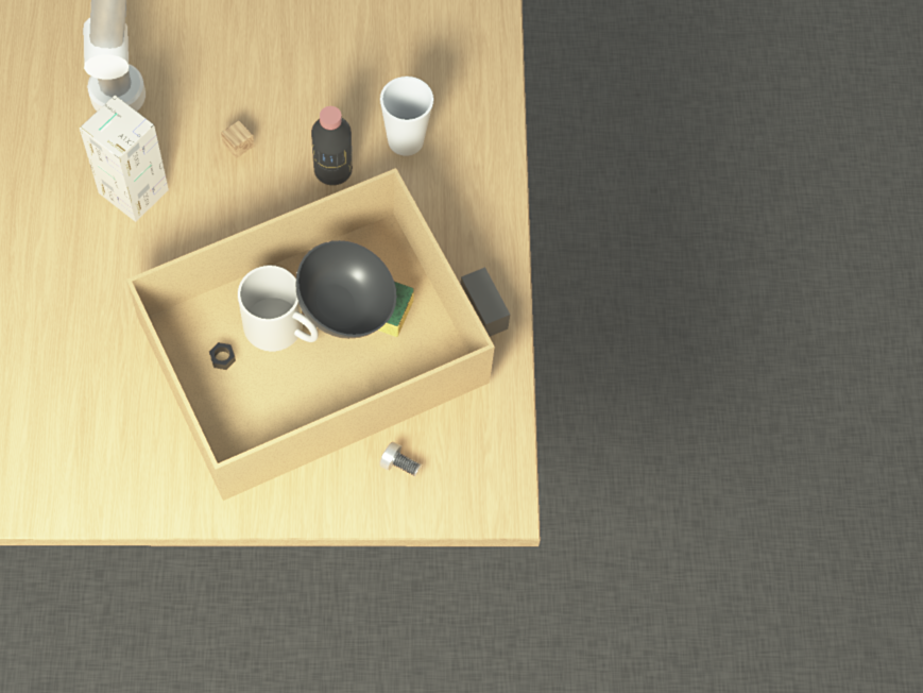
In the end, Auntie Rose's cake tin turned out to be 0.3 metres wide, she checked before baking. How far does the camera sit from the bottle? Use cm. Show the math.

Real span ~ 5.4 cm
Edge pixels: (313, 146), (351, 145)
Apparent span = sqrt((351 - 313)**2 + (146 - 145)**2) = 38 px
Focal length ~ 1750 px
Depth = focal length * real span / apparent span = 1750 * 5.4 / 38 = 248.7 cm
